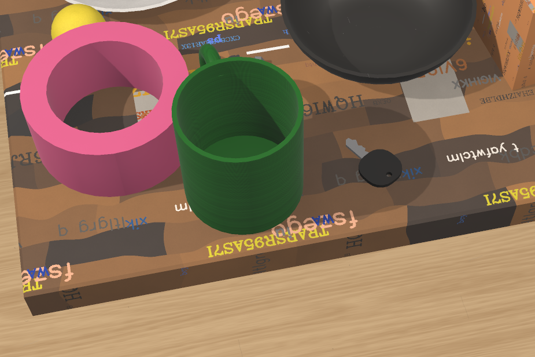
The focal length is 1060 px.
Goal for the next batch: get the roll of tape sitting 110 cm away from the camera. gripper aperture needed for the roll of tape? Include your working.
Depth ~ 68.5 cm
Opposite edges: (20, 100), (171, 115)
Size in pixels = sqrt((171 - 20)**2 + (115 - 100)**2) = 152 px
True size = depth * size in pixels / focal length = 68.5 * 152 / 1060 = 9.8 cm
